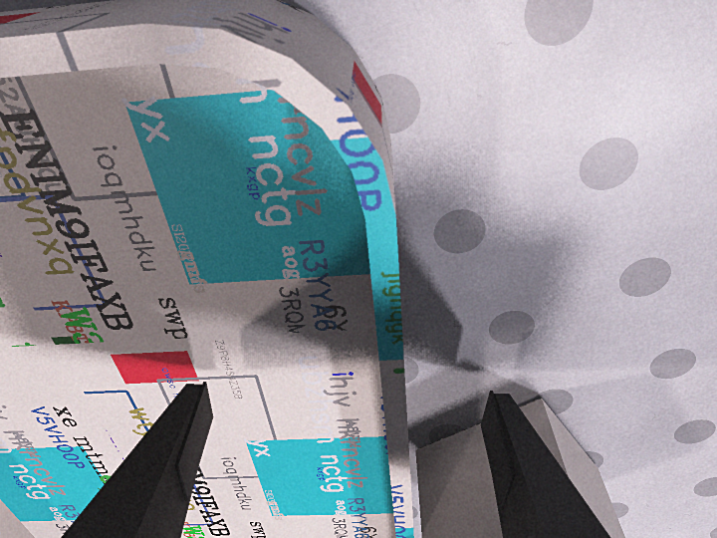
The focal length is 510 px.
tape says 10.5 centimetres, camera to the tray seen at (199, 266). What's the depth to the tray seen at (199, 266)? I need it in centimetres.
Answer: 10.5
